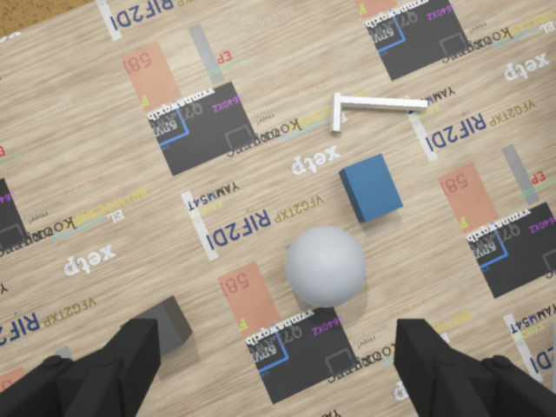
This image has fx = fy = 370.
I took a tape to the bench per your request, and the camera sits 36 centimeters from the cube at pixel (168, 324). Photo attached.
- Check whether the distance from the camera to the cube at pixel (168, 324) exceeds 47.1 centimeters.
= No
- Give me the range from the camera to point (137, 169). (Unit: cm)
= 41.4
